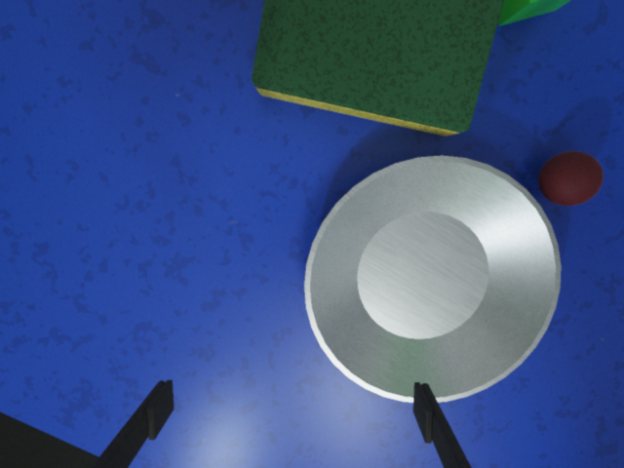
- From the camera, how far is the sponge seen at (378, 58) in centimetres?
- roughly 18.3 cm
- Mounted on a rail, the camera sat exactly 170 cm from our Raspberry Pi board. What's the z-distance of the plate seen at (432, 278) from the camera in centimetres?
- roughly 22.9 cm
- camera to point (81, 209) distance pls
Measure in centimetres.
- roughly 22.4 cm
